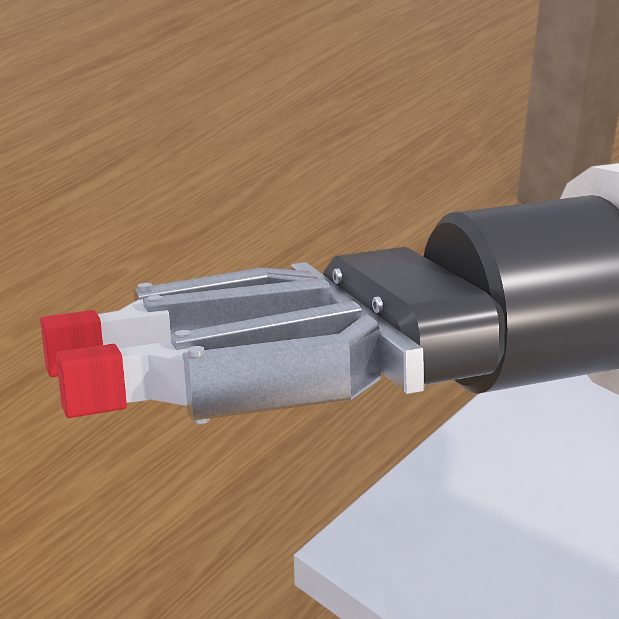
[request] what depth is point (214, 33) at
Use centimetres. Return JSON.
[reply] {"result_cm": 254.3}
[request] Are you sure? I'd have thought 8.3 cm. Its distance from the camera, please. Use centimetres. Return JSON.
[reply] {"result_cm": 254.3}
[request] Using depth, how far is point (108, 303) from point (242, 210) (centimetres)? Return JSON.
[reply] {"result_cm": 31.2}
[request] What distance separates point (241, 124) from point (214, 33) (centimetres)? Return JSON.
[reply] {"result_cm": 38.3}
